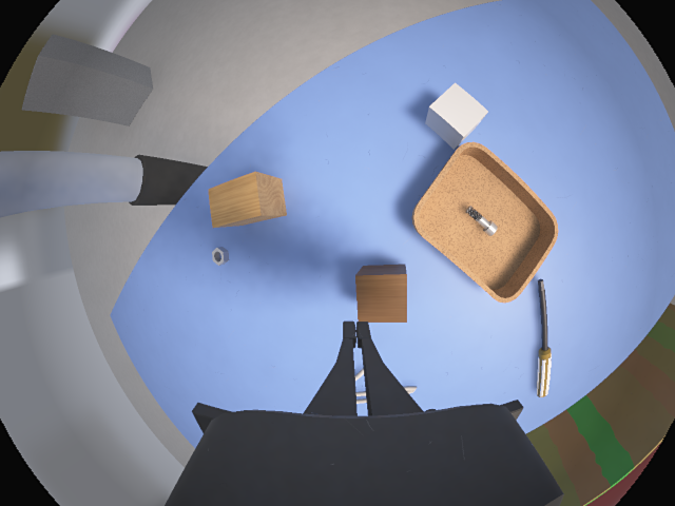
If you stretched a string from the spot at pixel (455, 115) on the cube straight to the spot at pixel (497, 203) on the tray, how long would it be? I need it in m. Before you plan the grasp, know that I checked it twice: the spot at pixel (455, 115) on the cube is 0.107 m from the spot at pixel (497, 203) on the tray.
0.107 m

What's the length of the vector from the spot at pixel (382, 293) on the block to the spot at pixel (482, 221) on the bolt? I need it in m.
0.13 m

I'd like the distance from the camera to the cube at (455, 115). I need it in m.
0.176 m

